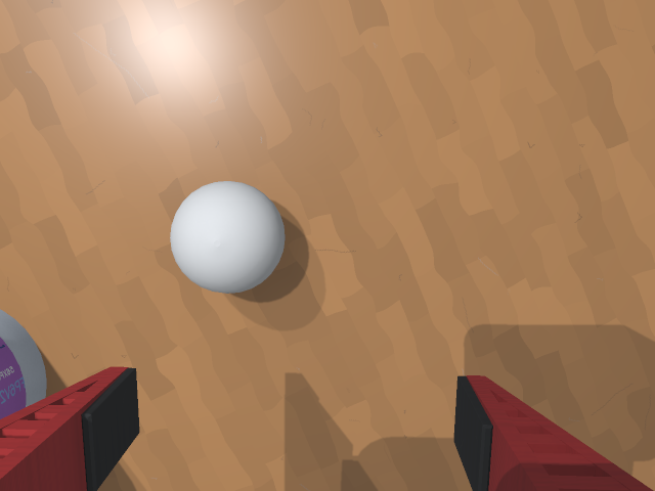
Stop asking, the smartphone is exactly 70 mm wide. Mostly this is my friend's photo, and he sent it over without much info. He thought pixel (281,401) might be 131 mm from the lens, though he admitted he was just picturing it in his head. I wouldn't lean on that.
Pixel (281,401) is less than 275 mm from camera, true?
Yes.
